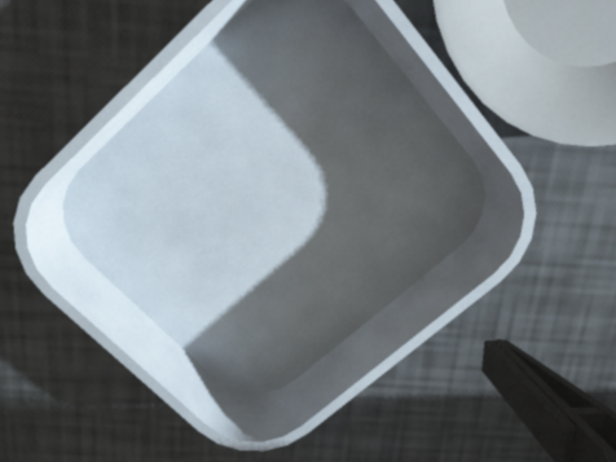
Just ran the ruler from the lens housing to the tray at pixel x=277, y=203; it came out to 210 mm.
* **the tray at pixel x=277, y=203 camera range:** 210 mm
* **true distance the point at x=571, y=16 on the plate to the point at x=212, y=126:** 147 mm
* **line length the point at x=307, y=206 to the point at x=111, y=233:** 84 mm
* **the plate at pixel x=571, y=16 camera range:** 198 mm
